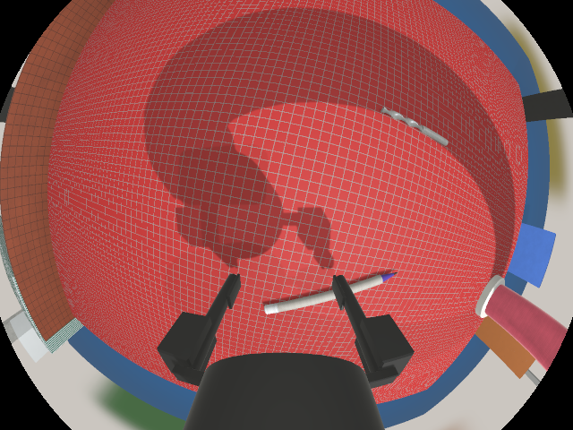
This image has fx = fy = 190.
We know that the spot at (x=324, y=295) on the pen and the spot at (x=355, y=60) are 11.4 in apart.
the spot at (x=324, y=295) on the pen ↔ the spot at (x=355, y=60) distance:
11.4 in
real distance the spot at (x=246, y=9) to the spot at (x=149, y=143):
9.2 in
